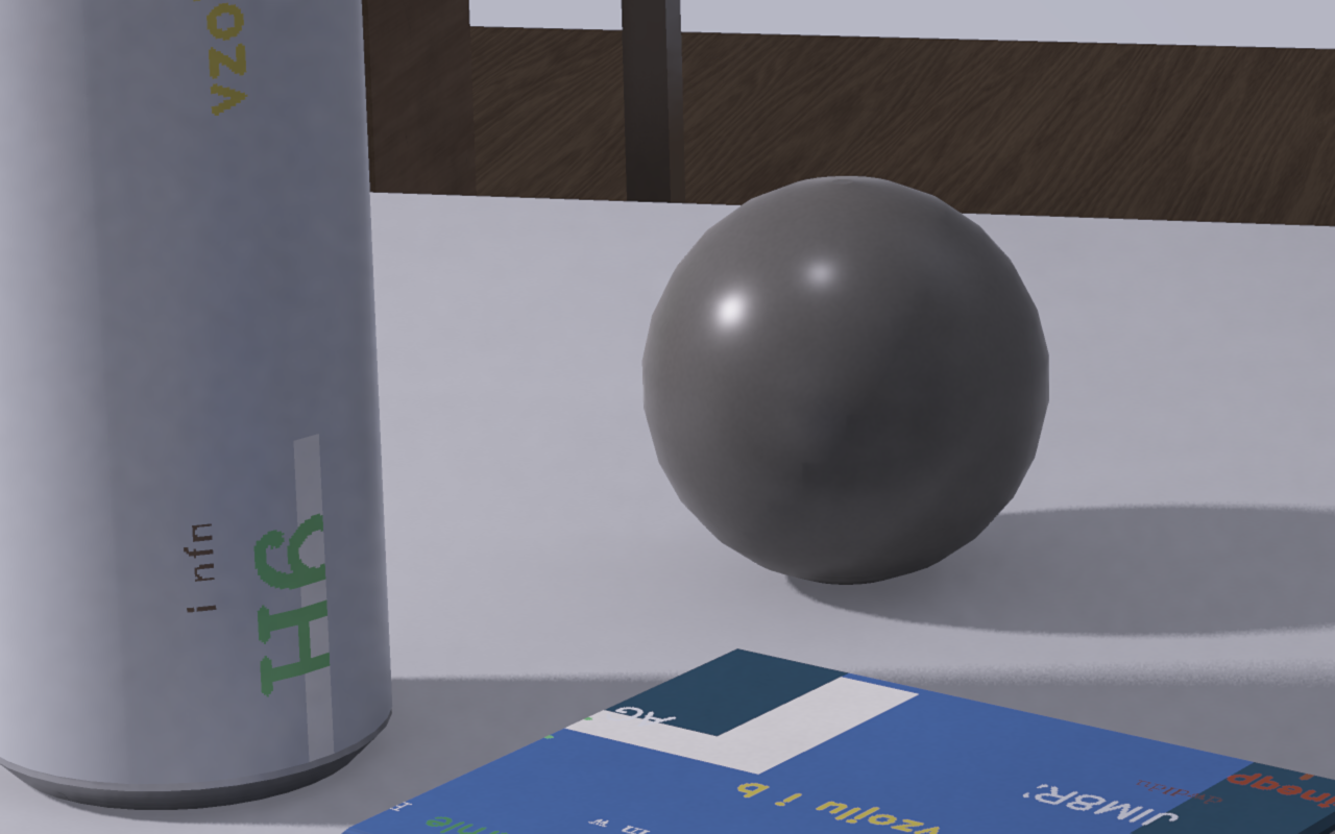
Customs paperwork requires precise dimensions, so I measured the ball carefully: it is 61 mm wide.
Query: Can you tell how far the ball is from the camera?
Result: 702 mm
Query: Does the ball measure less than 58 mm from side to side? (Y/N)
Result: N
